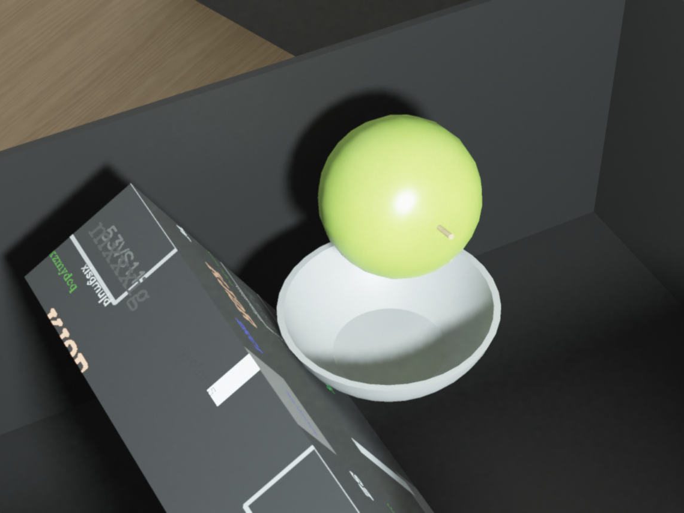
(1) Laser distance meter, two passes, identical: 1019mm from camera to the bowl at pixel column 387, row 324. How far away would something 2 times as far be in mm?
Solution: 2038mm
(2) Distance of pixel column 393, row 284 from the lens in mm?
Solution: 1029mm
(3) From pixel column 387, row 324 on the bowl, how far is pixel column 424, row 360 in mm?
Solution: 32mm
